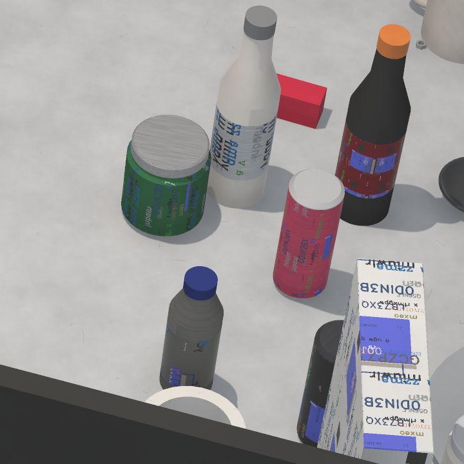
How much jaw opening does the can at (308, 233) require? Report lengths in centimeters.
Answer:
My estimate is 5 cm.
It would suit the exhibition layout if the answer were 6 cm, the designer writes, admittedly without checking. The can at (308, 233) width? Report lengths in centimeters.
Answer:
My estimate is 5 cm.
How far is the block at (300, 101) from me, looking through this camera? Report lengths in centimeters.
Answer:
262 cm.
